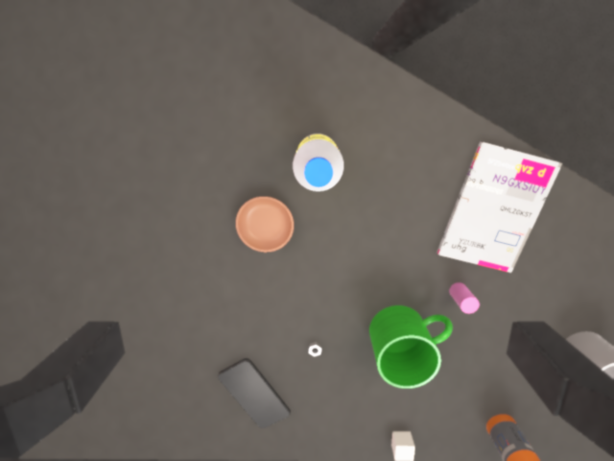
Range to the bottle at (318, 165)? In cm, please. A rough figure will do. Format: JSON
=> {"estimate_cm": 38}
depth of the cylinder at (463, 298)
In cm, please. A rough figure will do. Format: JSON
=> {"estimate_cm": 55}
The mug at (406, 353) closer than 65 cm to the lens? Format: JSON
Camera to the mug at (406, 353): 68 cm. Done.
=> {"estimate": false}
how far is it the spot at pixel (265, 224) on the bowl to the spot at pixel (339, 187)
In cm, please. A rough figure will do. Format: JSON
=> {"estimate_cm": 14}
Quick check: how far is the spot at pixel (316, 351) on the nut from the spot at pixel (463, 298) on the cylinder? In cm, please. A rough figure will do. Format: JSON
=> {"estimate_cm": 28}
